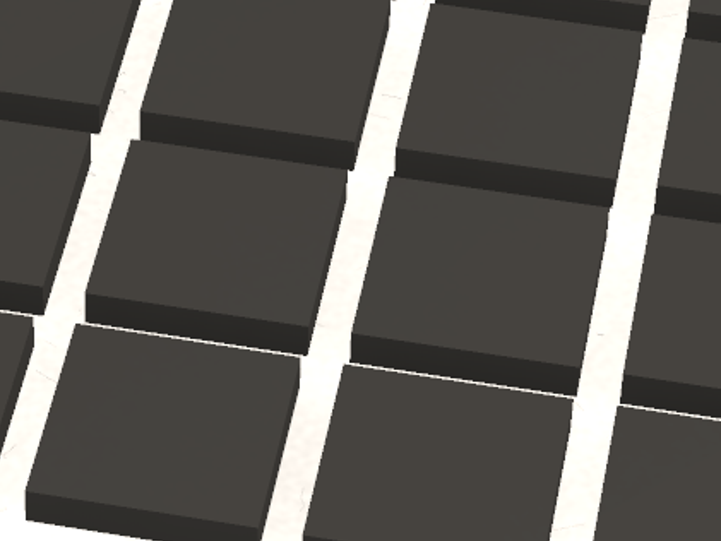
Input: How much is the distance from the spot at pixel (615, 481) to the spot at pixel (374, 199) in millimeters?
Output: 34 mm
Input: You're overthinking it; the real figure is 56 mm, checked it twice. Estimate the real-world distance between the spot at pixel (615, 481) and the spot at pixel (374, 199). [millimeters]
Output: 56 mm
